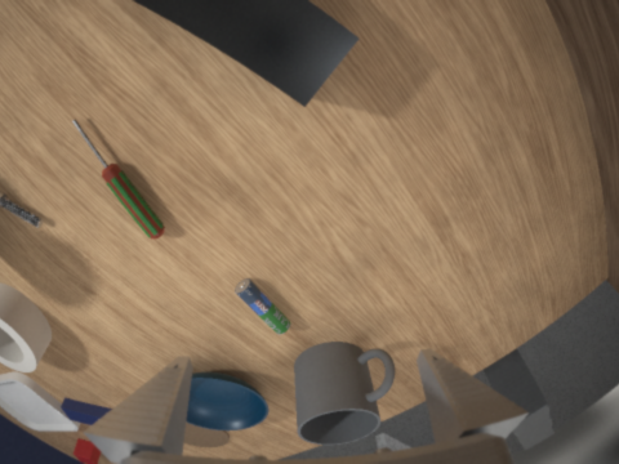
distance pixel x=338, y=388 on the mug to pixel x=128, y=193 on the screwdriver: 257 millimetres
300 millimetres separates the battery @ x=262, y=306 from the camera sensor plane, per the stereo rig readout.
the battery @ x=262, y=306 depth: 300 millimetres
